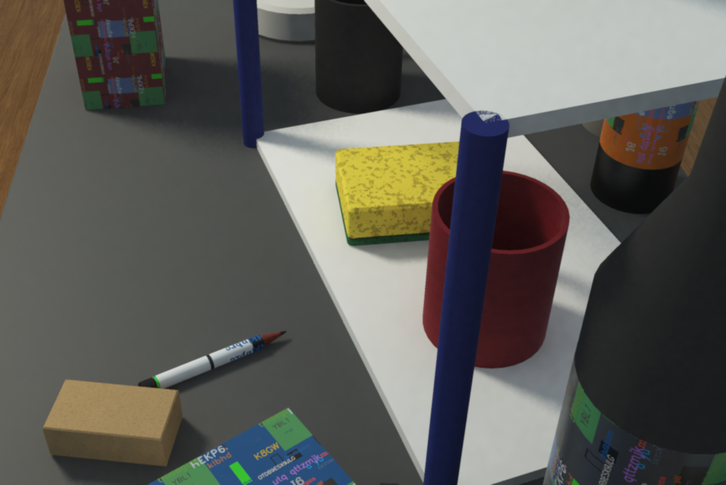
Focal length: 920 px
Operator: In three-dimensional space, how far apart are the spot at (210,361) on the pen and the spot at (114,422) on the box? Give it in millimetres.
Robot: 74 millimeters
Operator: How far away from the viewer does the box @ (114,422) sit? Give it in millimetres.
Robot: 488 millimeters
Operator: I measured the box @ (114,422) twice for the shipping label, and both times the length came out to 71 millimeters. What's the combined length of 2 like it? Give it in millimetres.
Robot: 142 millimeters
